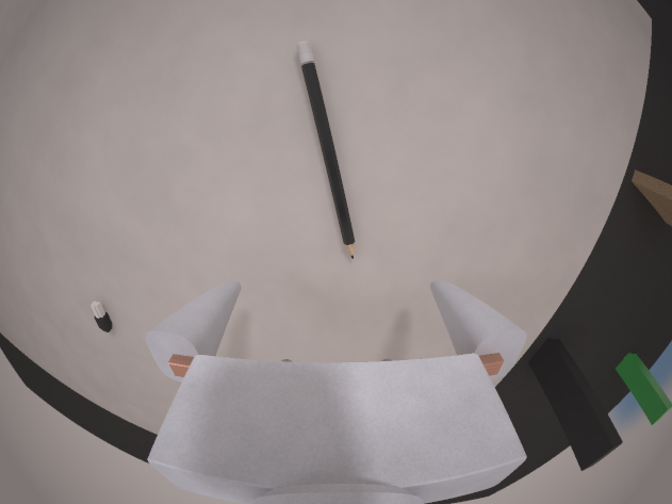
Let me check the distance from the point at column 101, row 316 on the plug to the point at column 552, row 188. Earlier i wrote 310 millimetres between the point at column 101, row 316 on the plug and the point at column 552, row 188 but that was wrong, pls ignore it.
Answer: About 410 millimetres.
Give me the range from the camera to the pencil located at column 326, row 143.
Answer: About 143 millimetres.
